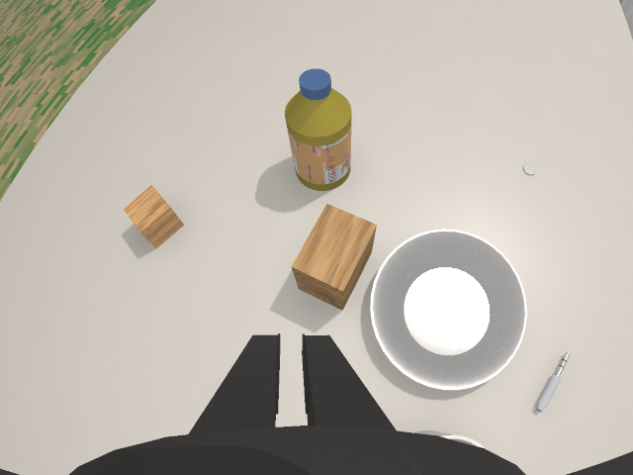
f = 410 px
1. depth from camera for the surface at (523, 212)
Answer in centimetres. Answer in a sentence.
The camera is 45.3 centimetres from the surface at (523, 212).
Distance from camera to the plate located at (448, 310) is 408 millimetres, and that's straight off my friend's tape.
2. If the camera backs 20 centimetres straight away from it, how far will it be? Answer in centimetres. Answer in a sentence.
That would be 60.8 centimetres.
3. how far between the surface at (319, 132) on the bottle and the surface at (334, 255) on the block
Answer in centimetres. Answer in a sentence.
I get 12 centimetres.
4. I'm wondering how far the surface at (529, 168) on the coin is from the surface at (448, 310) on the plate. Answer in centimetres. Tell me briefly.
22.6 centimetres
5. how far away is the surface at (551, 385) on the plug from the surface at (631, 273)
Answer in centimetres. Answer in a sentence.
I get 19.6 centimetres.
